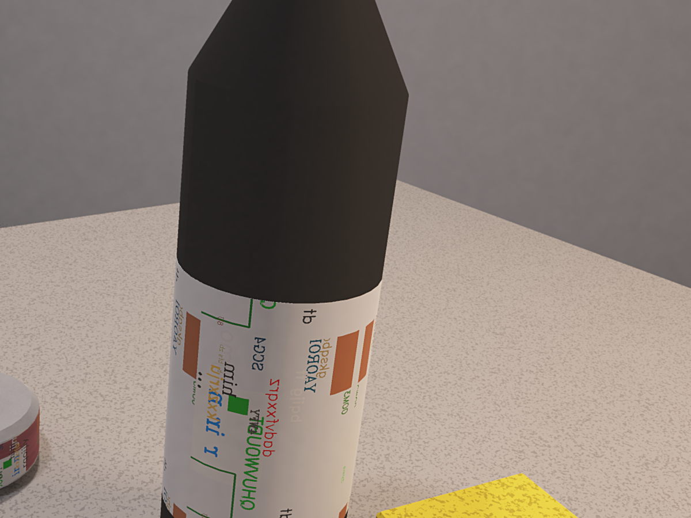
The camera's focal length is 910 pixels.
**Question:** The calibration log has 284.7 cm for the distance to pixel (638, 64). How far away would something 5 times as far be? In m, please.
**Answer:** 14.235 metres

